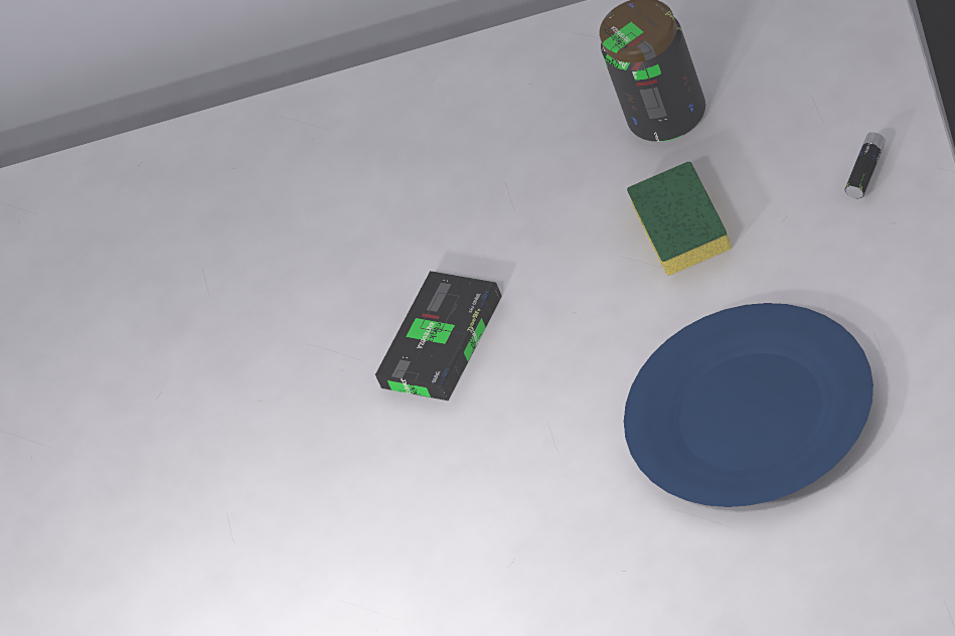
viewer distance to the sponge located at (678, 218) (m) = 3.38
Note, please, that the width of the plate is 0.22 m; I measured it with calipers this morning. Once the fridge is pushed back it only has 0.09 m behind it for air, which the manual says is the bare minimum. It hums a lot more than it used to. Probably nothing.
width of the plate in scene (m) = 0.22
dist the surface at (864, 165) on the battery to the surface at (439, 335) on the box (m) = 0.41
